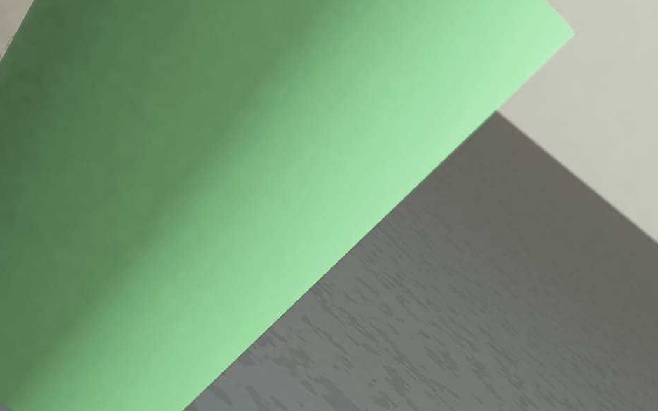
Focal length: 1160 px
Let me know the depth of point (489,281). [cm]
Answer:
Estimated at 59.8 cm.
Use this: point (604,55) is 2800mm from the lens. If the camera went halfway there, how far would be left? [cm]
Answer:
That comes to 140 cm.
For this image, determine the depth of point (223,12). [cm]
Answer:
Depth: 15.9 cm.
